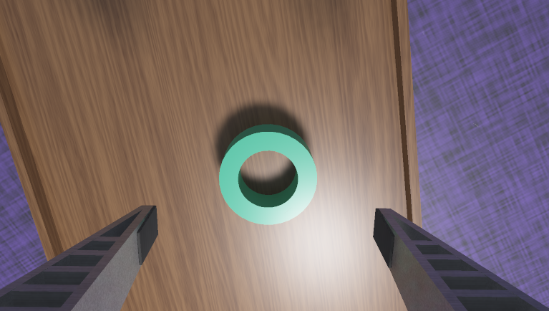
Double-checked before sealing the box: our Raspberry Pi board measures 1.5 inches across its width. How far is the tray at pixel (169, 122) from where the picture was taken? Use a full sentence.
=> In camera coordinates, the tray at pixel (169, 122) has a depth of 9.5 inches.
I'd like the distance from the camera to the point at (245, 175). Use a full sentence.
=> The point at (245, 175) is at a depth of 9.9 inches.
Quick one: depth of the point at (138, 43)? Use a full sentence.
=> The camera is separated from the point at (138, 43) by 9.1 inches.
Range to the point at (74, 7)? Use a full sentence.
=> Measured from the camera, the point at (74, 7) is 8.9 inches away.
